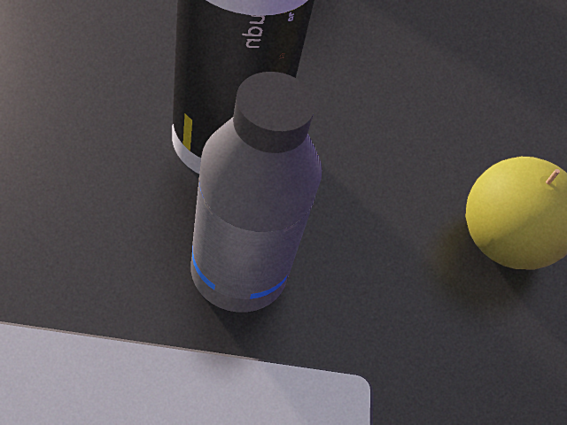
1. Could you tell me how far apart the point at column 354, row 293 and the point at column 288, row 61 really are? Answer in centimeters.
~12.6 cm
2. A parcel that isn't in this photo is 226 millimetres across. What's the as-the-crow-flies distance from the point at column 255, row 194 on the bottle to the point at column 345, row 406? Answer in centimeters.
~11.6 cm
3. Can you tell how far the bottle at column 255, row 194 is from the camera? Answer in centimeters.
~28.3 cm
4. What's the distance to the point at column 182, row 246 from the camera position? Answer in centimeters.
~37.8 cm
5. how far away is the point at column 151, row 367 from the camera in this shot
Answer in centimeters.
~32.7 cm
